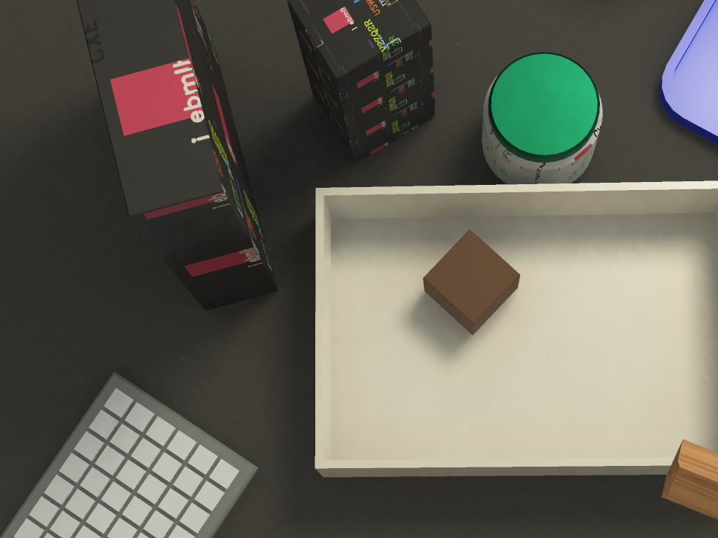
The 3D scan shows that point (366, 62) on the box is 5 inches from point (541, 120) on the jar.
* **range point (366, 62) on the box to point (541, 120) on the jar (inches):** 5
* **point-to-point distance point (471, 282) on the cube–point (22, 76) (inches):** 12
